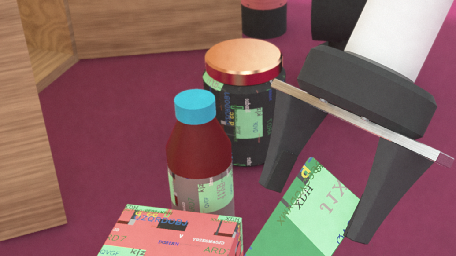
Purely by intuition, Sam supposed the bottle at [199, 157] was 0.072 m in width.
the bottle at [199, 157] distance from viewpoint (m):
0.538
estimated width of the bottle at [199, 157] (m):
0.049
